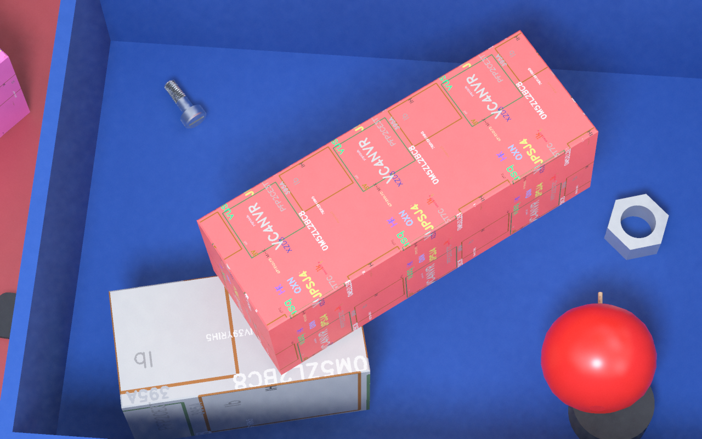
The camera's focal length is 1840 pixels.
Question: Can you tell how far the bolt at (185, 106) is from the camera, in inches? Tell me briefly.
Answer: I'd estimate 43.7 inches.

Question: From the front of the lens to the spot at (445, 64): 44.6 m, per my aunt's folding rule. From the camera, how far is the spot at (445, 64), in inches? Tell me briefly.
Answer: I think there's been a mix-up: it looks like 44.6 inches, not 44.6 m.

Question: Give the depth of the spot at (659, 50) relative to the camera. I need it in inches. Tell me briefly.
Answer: It's roughly 43.2 inches from the lens.

